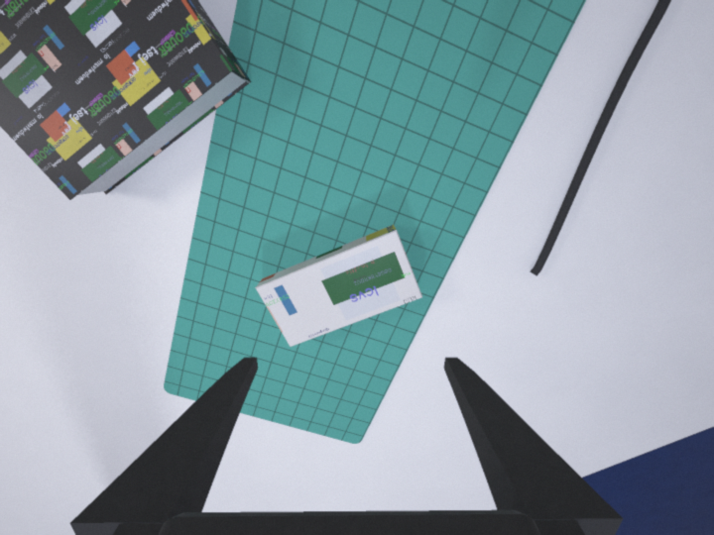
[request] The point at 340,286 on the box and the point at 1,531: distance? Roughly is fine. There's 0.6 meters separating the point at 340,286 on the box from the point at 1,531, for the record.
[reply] 0.6 meters
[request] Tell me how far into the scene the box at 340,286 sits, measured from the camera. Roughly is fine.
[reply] Around 0.26 meters
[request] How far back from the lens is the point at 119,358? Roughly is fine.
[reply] Around 0.32 meters
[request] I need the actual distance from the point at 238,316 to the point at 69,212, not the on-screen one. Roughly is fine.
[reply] Around 0.17 meters
